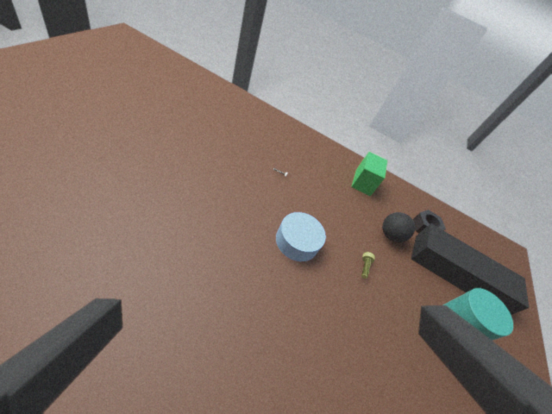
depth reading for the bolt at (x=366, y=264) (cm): 36.1
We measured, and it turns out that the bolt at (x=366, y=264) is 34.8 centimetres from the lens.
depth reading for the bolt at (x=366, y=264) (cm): 34.8
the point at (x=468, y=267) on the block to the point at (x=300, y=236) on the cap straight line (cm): 22.1
